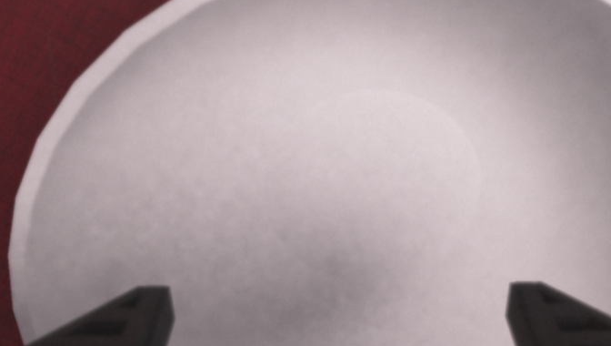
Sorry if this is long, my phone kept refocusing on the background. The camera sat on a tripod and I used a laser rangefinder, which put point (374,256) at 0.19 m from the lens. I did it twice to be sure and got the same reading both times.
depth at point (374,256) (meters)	0.19
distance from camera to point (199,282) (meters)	0.18
